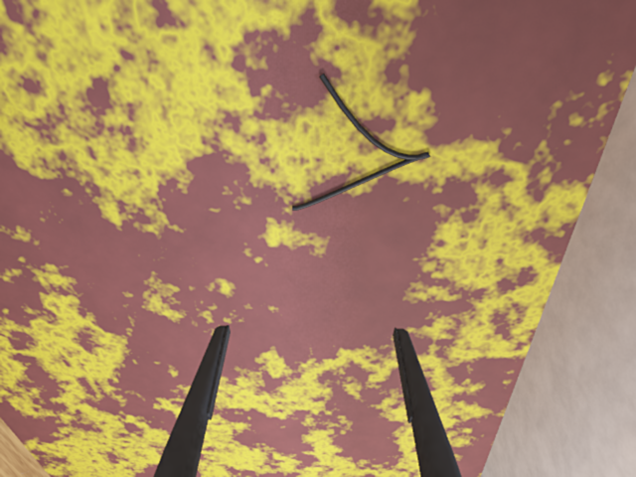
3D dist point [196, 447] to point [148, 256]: 428 mm.
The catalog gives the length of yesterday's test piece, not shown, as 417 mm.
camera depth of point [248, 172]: 413 mm.
